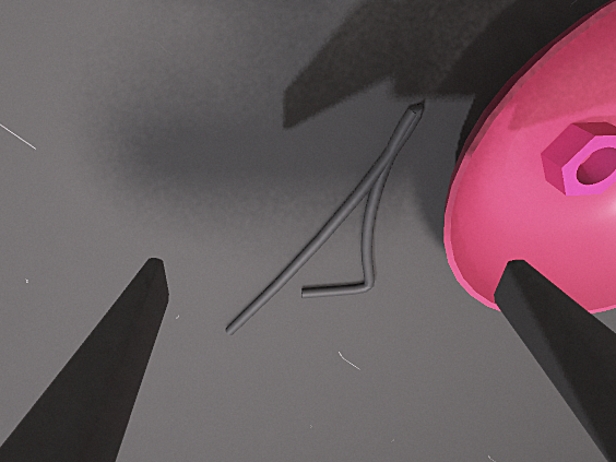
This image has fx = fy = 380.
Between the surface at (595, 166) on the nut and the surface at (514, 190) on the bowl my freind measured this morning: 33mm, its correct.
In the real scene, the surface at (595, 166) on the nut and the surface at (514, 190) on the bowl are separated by 33mm, point to point.
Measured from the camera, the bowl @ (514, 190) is 194mm away.
